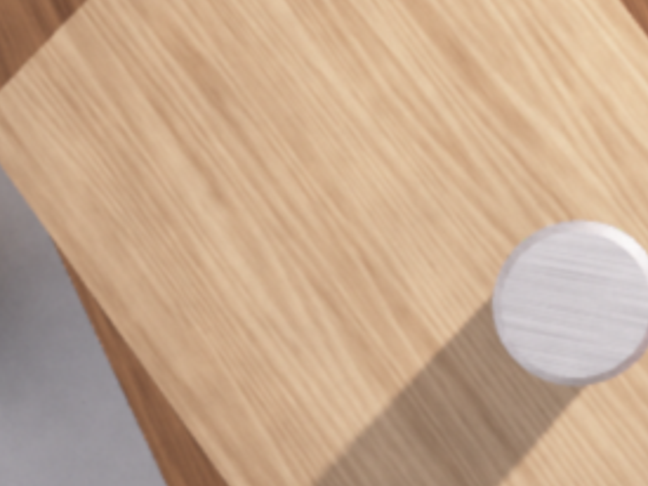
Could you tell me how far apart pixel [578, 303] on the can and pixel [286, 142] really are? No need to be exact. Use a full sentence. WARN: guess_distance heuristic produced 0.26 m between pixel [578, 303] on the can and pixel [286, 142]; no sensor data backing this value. The Euclidean distance from pixel [578, 303] on the can to pixel [286, 142] measures 0.22 m.
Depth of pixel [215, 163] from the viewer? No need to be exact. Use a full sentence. The depth at pixel [215, 163] is 0.54 m.
